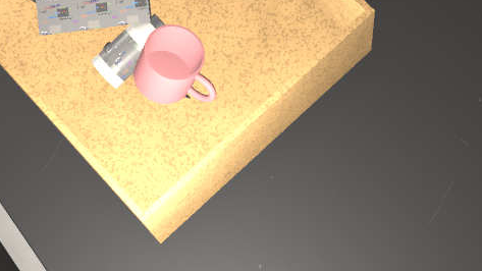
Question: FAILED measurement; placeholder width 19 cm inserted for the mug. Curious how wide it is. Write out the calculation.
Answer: Distance ≈ 170.8 cm
Endpoints: (136, 65), (203, 62)
Apparent span = sqrt((203 - 136)^2 + (65 - 62)^2) = 67 px
Focal length ≈ 1270 px
Real span = distance * apparent span / focal length = 170.8 * 67 / 1270 = 9.0 cm
